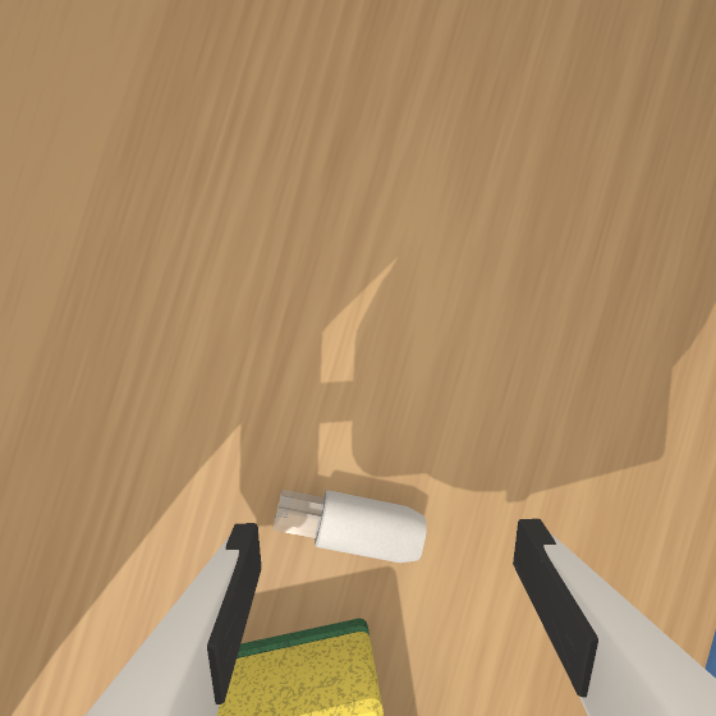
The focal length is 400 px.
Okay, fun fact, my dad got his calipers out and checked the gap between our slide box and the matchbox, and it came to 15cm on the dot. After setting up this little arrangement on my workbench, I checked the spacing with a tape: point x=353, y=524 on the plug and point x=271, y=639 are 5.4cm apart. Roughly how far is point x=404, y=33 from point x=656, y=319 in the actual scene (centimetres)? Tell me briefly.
14.4cm

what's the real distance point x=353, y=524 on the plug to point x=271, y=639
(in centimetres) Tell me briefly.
I get 5.4cm.

